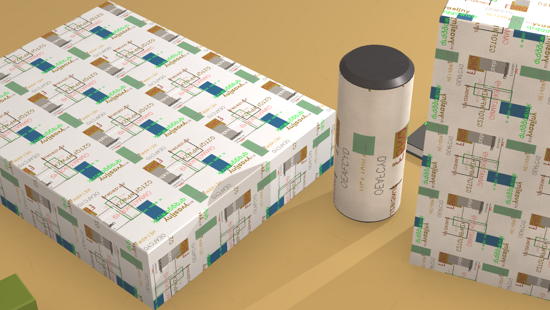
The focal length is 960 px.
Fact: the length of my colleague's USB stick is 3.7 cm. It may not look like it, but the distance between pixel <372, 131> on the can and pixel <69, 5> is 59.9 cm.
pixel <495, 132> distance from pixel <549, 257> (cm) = 14.4
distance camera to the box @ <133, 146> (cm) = 98.2
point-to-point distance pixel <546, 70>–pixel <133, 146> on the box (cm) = 42.2
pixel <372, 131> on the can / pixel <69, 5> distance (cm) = 59.9
